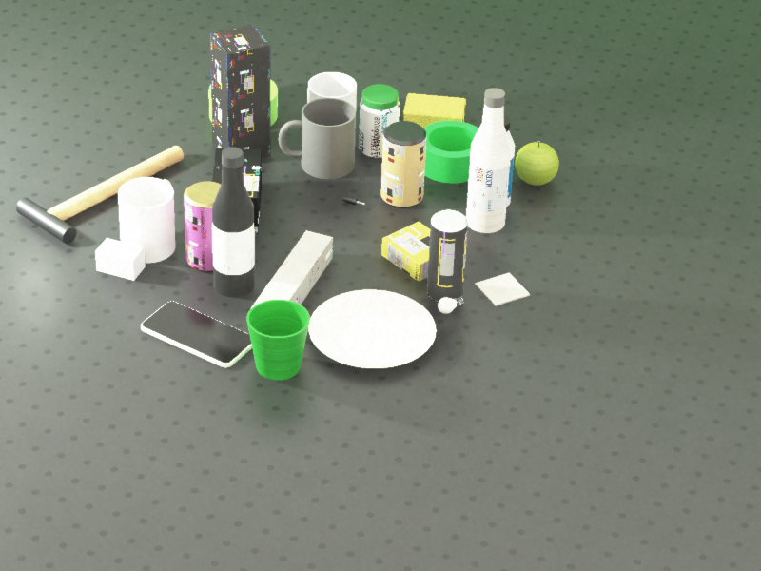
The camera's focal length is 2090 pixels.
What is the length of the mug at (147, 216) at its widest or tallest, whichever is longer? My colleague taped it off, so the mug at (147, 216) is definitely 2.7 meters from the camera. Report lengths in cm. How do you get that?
Distance from the camera: about 270.0 cm (your figure)
Opposite edges: (145, 177), (148, 262)
Size in pixels = sqrt((148 - 145)^2 + (262 - 177)^2) = 85 px
Real size = distance from the camera * size in pixels / focal length = 270.0 * 85 / 2090 = 11.0 cm
